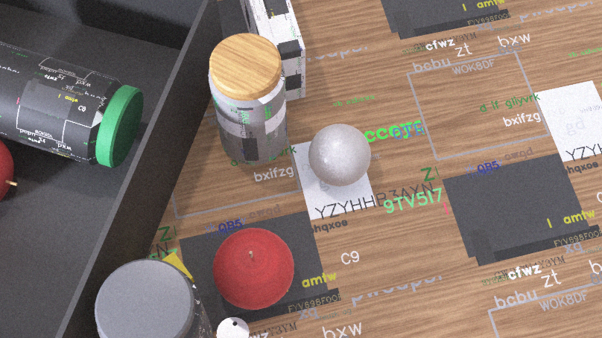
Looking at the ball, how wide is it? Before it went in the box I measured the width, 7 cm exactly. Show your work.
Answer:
True size = 7.0 cm (as stated)
No estimate is needed, so the answer is 7.0 cm.
